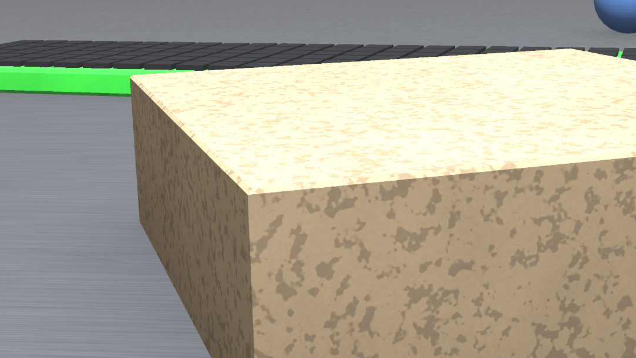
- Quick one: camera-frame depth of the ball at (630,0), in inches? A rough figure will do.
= 31
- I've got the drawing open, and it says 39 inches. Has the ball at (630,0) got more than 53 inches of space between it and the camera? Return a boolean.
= False
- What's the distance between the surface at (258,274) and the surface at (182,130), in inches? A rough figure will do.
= 3
